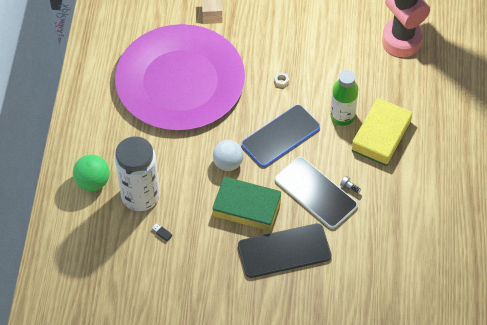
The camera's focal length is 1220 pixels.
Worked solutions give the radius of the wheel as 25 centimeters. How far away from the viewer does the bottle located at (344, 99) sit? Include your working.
Actual span ≈ 4.6 cm
Endpoints: (332, 96), (357, 99)
Apparent span = √((357 − 332)² + (99 − 96)²) = 25 px
Depth = focal length × actual span ÷ apparent span = 1220 × 4.6 ÷ 25 = 224.5 cm
